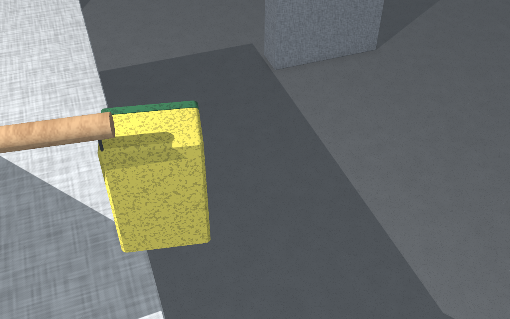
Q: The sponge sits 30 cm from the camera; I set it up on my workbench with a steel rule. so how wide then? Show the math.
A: Distance ≈ 30.0 cm (given)
Edges: (104, 181), (205, 172)
Apparent size = √((205 - 104)² + (181 - 172)²) = 101 px
Focal length ≈ 530 px
True size = distance × apparent size / focal length = 30.0 × 101 / 530 = 5.7 cm
